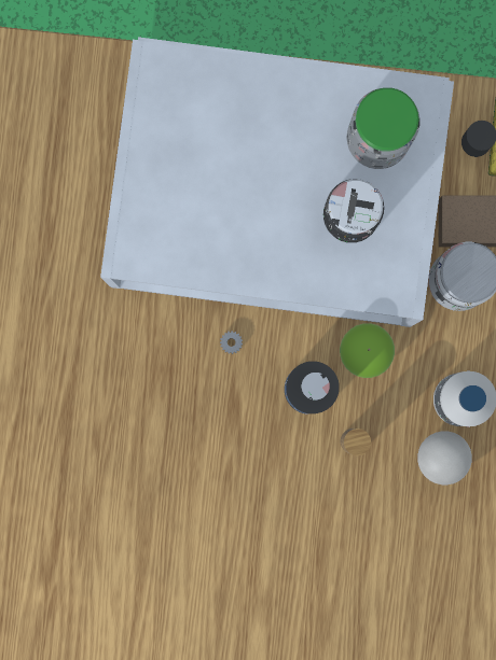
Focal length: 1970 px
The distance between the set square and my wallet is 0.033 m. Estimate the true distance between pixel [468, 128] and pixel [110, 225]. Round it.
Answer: 0.4 m
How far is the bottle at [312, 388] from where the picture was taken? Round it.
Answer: 2.1 m
